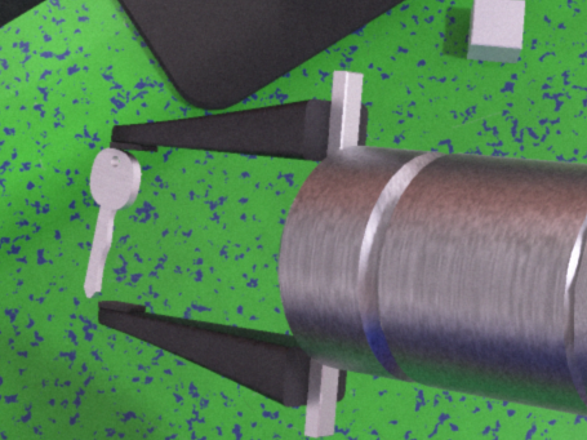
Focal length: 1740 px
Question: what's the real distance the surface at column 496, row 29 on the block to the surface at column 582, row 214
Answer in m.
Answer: 0.538

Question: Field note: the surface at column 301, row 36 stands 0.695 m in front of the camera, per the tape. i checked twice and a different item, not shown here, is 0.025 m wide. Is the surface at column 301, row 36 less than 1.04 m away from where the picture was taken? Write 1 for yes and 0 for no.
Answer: 1

